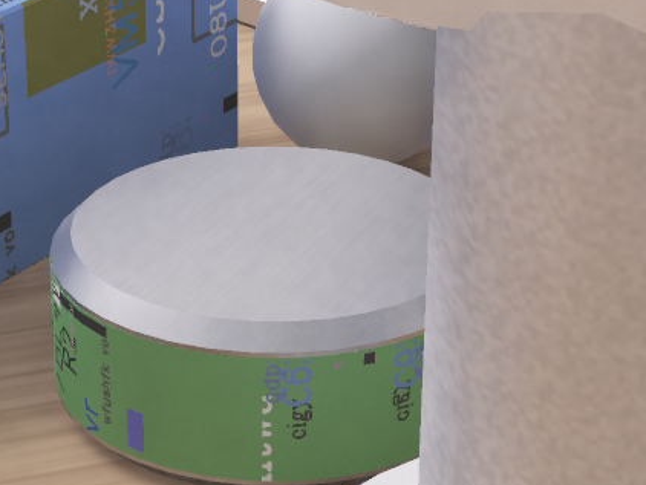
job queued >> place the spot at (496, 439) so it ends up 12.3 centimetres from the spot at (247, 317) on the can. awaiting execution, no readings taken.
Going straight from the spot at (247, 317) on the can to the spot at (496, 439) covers 12.7 centimetres.
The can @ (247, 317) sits 38.4 centimetres from the camera.
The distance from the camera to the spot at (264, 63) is 51.2 centimetres.
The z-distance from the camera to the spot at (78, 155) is 48.3 centimetres.
